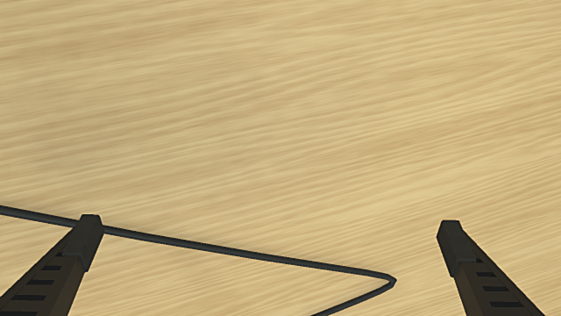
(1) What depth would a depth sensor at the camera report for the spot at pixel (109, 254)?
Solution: 17.9 centimeters
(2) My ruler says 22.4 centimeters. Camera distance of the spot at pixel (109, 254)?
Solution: 22.4 centimeters
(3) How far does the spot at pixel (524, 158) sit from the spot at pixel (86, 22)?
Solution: 26.4 centimeters
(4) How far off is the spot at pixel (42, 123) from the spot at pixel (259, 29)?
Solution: 10 centimeters
